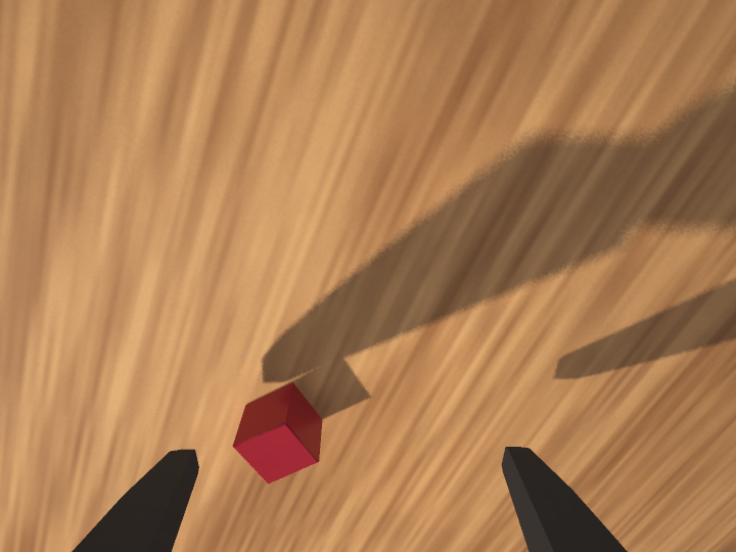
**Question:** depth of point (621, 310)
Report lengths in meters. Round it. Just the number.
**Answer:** 0.14

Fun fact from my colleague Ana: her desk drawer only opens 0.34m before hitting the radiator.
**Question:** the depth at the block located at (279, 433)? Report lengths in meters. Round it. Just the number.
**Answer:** 0.13

